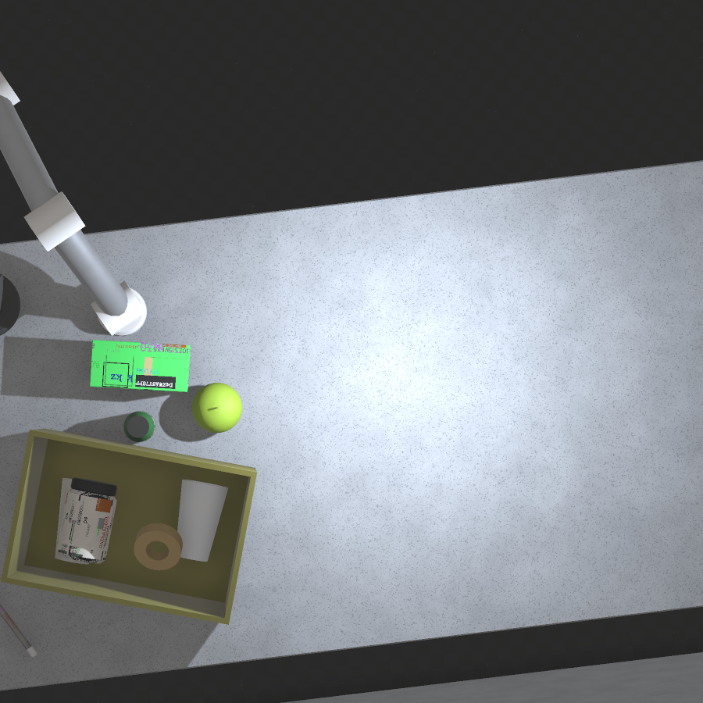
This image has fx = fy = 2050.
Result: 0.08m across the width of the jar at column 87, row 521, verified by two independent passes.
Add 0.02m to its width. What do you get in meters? That would be 0.1m.
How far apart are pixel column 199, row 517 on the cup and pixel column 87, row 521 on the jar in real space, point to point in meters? I get 0.2m.
